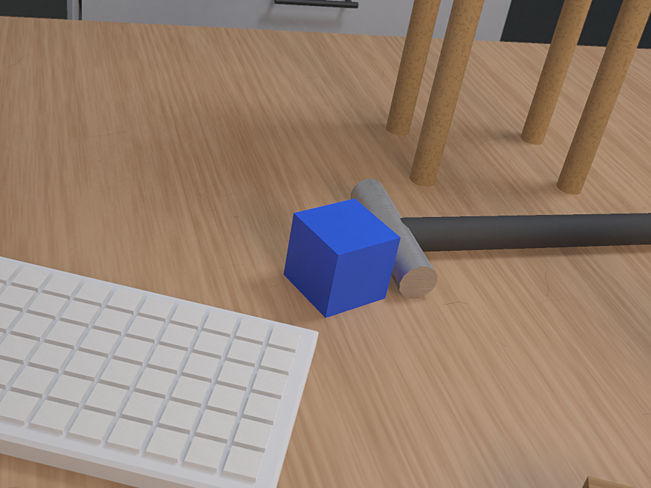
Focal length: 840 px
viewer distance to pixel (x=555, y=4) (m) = 4.109
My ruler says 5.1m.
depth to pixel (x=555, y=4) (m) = 5.1
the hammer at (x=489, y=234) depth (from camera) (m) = 0.752
